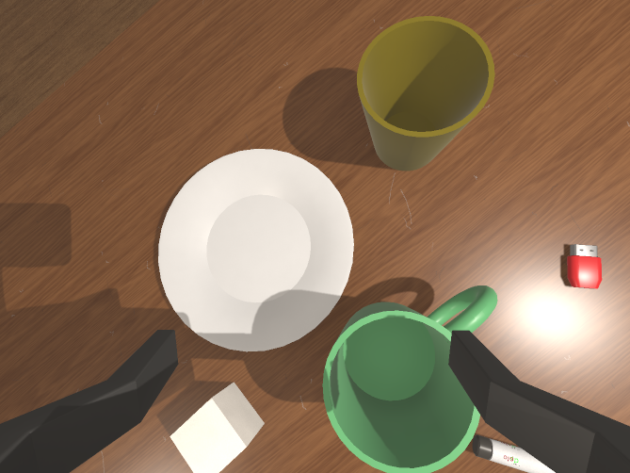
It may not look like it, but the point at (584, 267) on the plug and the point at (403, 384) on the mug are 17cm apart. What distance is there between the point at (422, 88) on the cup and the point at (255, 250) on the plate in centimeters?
around 20.3cm

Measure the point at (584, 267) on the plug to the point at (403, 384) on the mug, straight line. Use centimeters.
17cm

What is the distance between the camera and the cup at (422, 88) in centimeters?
around 27.6cm

